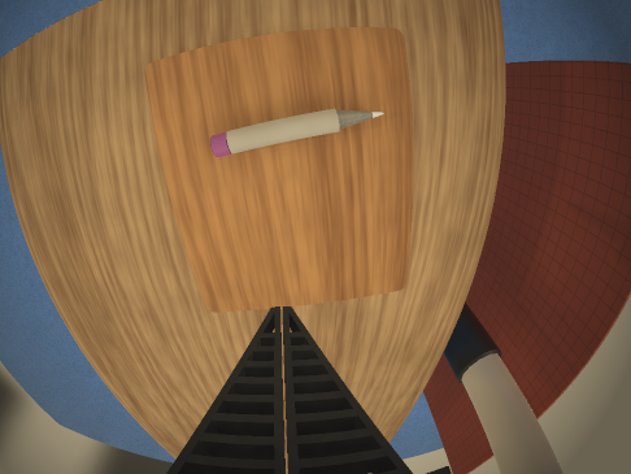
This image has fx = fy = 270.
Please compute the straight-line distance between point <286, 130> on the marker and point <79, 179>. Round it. About 22 cm apart.
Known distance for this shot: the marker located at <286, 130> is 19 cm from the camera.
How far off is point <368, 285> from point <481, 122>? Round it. Straight line: 20 cm.
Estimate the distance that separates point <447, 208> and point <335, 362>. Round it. I get 24 cm.
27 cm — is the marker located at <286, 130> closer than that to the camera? Yes
